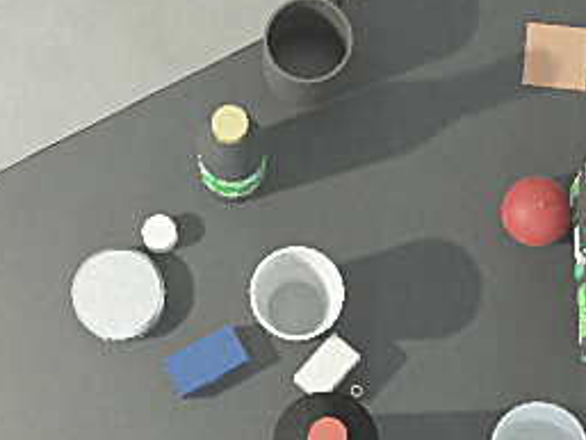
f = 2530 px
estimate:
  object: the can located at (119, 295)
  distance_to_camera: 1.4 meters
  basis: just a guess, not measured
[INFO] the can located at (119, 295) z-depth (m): 2.31
